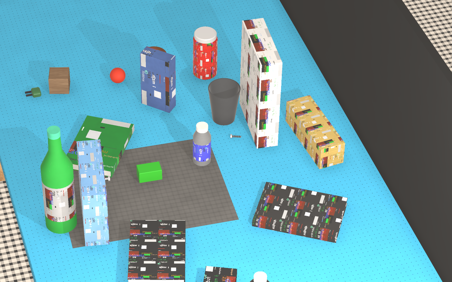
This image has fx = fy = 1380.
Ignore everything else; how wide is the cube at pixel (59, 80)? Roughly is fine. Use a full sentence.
The width across the cube at pixel (59, 80) works out to 6 centimetres.

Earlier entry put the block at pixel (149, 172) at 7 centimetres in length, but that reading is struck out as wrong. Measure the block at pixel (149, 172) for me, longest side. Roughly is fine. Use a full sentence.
The longest visible dimension of the block at pixel (149, 172) is 6 centimetres.

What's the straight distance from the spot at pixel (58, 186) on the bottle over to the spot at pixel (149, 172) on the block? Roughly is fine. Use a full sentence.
A straight line from the spot at pixel (58, 186) on the bottle to the spot at pixel (149, 172) on the block would be 30 centimetres long.

